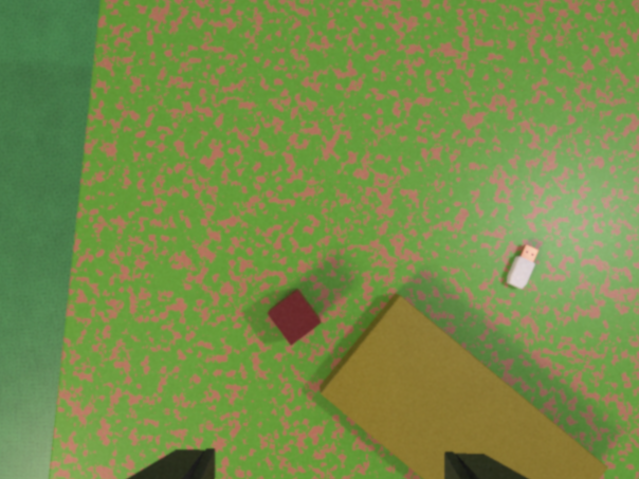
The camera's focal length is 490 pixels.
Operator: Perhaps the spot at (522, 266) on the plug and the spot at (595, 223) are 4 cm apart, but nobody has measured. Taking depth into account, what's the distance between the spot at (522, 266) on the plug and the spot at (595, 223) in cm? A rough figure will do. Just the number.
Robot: 8
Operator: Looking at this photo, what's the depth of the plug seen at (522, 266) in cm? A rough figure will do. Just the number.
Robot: 42
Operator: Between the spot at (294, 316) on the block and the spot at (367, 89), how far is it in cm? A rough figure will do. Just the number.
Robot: 21
